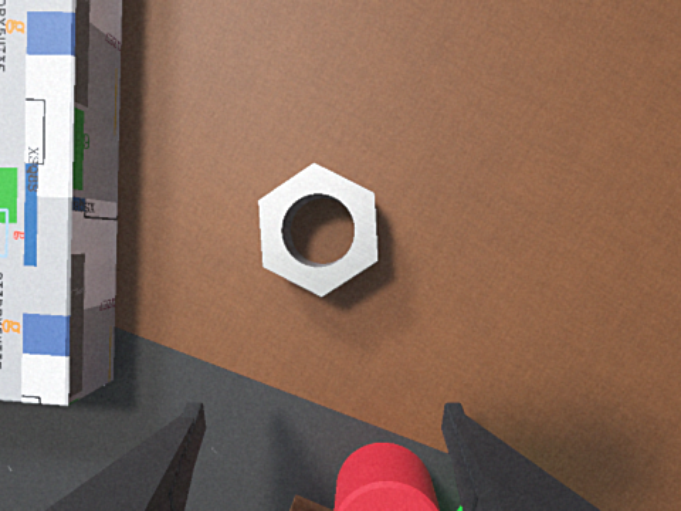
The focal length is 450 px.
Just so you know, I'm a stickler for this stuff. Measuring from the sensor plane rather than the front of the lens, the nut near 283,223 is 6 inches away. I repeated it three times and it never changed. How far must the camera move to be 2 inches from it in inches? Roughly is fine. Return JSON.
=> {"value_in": 4}
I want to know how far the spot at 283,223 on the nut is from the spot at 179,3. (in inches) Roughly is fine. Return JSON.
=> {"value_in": 4}
